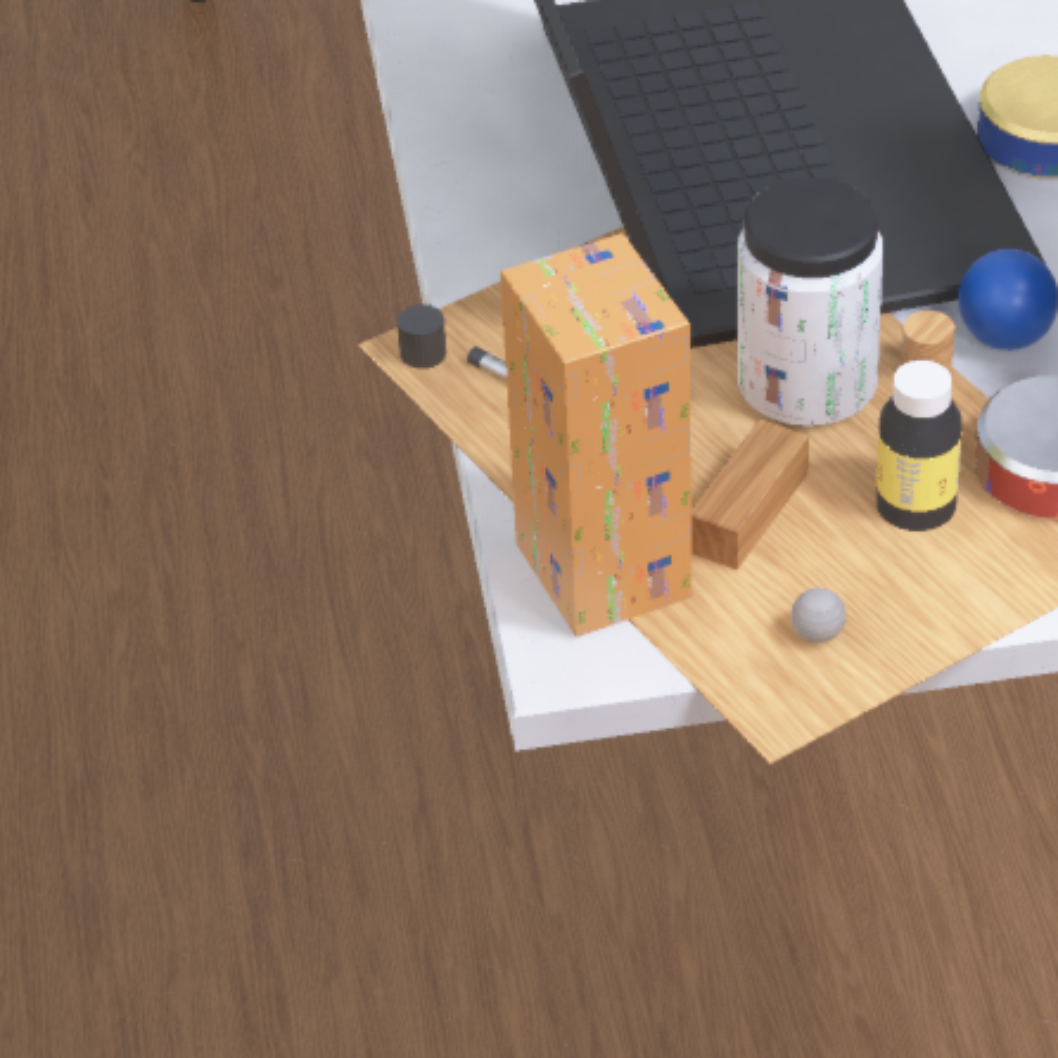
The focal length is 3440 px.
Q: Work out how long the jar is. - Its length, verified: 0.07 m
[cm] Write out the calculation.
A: Real span ~ 7.0 cm (as stated)
No estimate is needed, so the answer is 7.0 cm.
